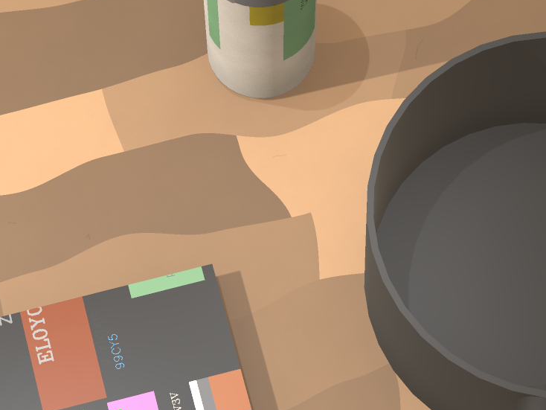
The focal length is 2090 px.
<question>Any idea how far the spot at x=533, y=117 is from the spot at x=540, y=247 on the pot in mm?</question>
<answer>65 mm</answer>
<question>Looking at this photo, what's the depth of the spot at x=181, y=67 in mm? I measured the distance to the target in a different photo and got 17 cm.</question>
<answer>1036 mm</answer>
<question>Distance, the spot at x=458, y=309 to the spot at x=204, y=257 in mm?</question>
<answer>123 mm</answer>
